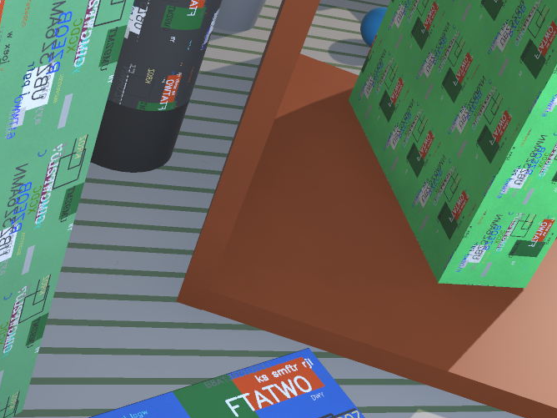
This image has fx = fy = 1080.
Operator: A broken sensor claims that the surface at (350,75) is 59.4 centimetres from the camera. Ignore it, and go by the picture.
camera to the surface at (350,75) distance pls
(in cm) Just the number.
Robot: 70.3
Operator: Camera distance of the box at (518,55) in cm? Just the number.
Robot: 50.7
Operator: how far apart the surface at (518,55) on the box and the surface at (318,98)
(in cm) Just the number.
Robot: 18.3
